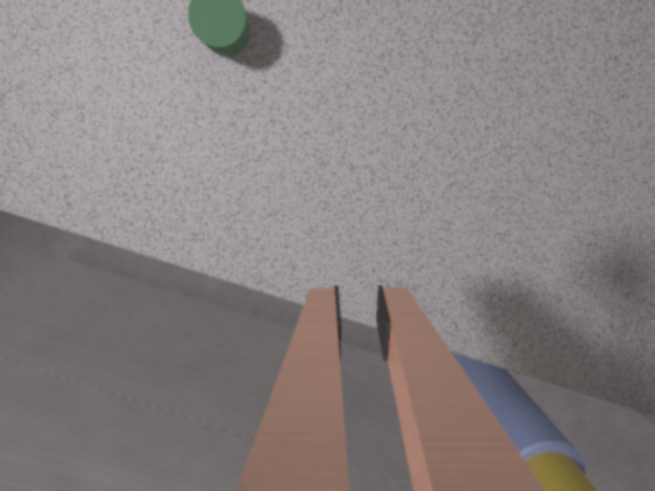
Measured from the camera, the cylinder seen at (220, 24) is 0.344 m away.
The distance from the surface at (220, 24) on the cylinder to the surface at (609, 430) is 1.5 m.
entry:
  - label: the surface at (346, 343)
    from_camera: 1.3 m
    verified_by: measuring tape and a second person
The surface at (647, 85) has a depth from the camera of 0.461 m.
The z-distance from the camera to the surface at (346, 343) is 1.3 m.
